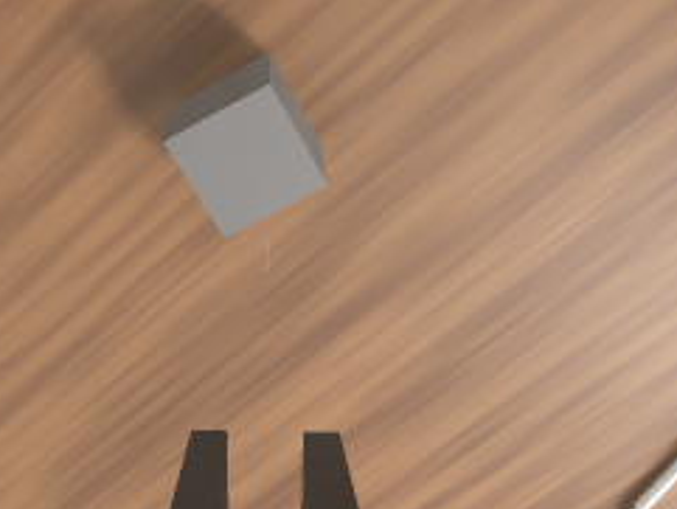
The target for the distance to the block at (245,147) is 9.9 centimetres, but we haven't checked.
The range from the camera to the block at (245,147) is 19.7 centimetres.
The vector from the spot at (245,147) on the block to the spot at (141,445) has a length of 9.4 centimetres.
